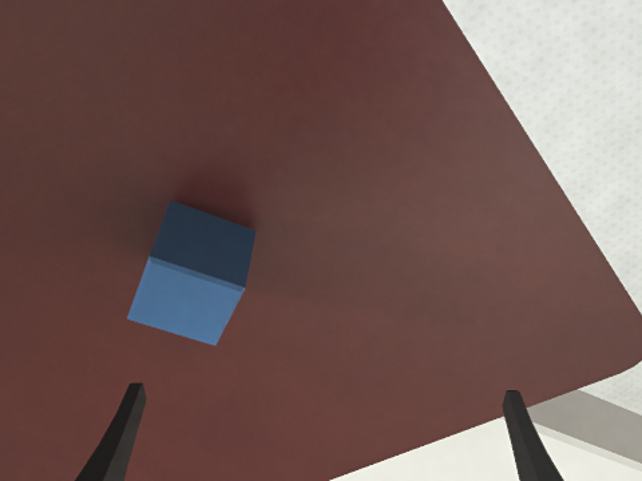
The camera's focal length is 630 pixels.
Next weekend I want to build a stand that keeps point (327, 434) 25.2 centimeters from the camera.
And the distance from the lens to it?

approx. 22.2 centimeters

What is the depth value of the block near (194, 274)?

approx. 14.3 centimeters

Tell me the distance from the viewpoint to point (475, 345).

approx. 18.8 centimeters

